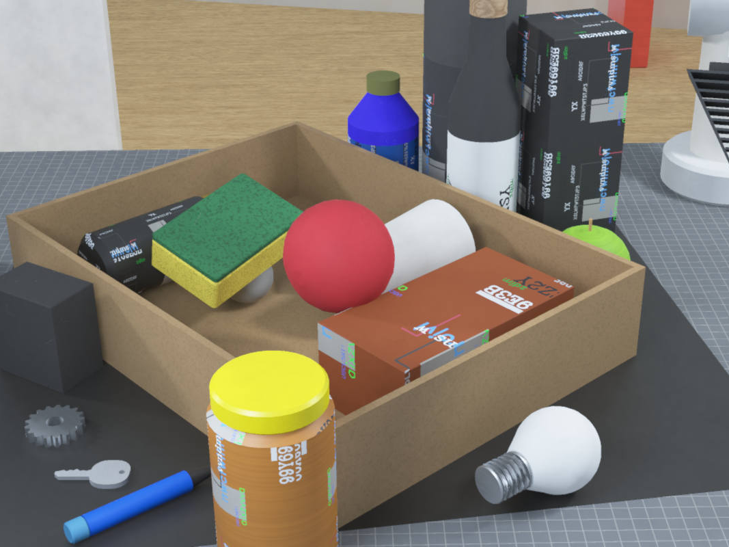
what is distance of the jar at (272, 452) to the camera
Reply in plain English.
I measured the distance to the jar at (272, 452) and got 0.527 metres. The answer is 0.527 metres.
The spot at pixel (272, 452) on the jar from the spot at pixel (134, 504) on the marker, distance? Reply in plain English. It comes to 0.115 metres.
